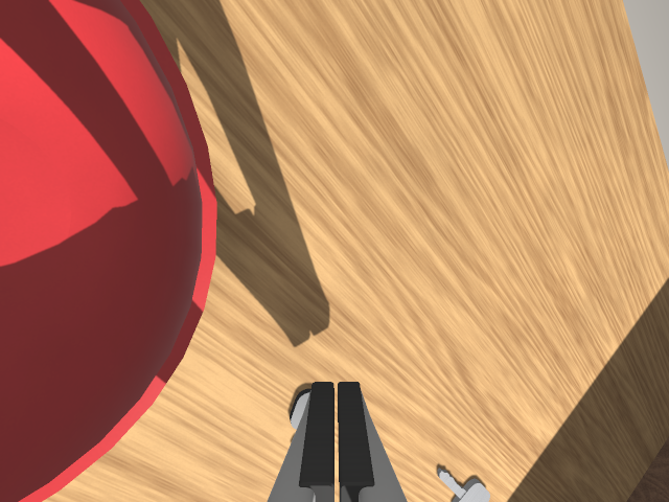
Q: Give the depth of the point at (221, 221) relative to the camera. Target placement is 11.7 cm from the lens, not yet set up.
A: Roughly 10.8 cm.
